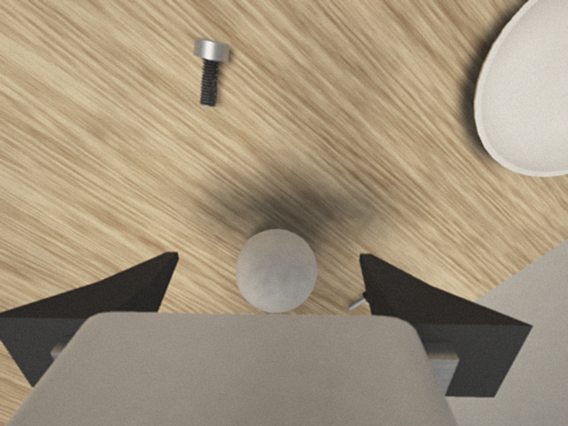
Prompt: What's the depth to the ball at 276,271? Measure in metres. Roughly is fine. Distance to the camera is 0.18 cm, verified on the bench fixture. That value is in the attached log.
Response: I think there's been a mix-up: it looks like 0.18 meters, not 0.18 cm.

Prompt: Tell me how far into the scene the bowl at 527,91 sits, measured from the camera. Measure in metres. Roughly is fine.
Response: 0.18 meters

